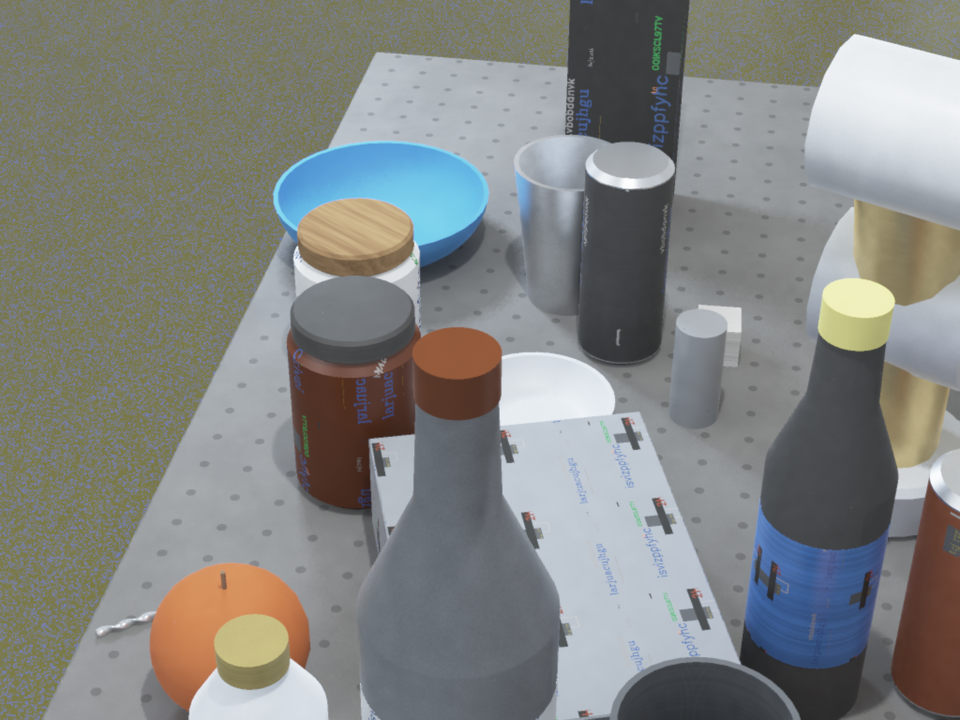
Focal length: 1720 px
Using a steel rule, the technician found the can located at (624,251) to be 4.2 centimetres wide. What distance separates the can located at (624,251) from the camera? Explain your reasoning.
Physical size ~ 4.2 cm (from the question)
Endpoints: (581, 251), (667, 255)
Size in pixels = sqrt((667 - 581)**2 + (255 - 251)**2) = 86 px
Distance = focal length * physical size / size in pixels = 1720 * 4.2 / 86 = 84.0 cm
